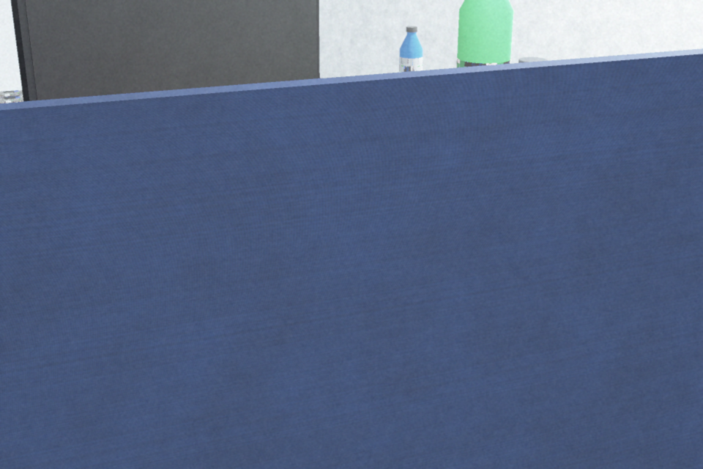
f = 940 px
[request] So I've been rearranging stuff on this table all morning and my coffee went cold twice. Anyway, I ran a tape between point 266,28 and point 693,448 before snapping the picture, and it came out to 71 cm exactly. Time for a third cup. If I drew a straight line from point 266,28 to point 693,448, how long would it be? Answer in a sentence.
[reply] It's 71 cm.
